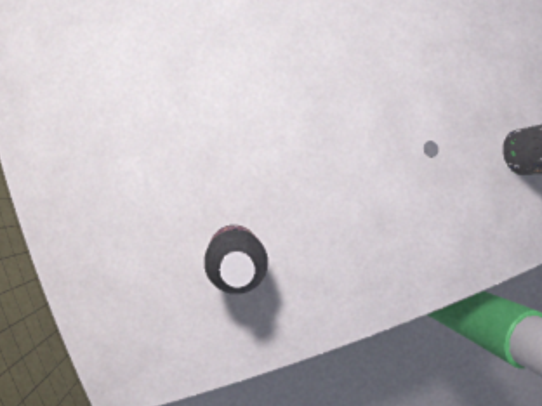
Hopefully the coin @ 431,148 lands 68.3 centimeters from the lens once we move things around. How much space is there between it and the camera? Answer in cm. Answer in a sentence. Relative to the camera, the coin @ 431,148 sits at a depth of 58.5 centimeters.
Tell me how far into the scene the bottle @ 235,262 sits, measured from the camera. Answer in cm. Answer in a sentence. The distance from the camera to the bottle @ 235,262 is 39.4 centimeters.
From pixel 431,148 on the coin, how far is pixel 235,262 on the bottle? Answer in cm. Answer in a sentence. As the crow flies, pixel 431,148 on the coin to pixel 235,262 on the bottle is 33.6 centimeters.
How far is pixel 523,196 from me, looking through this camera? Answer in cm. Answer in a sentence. The distance between the lens and pixel 523,196 is 60.2 centimeters.
